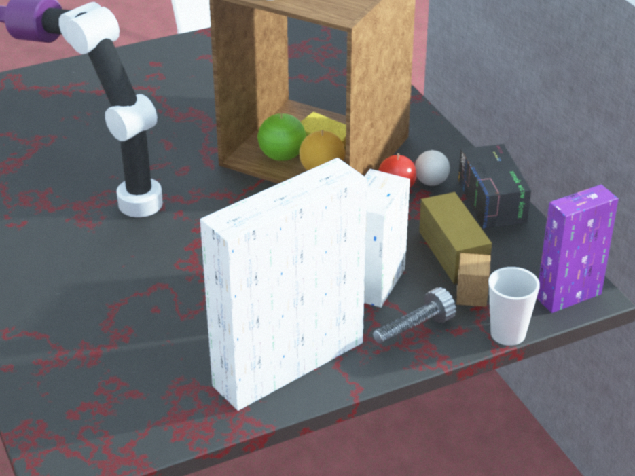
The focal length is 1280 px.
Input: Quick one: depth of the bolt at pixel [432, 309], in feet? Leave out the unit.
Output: 5.8
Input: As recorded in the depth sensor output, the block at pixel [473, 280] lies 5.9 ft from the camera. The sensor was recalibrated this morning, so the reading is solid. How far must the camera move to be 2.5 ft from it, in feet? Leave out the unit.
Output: 3.4
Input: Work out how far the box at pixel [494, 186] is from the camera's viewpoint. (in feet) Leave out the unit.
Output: 6.4
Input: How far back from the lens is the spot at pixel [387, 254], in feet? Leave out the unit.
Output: 5.9
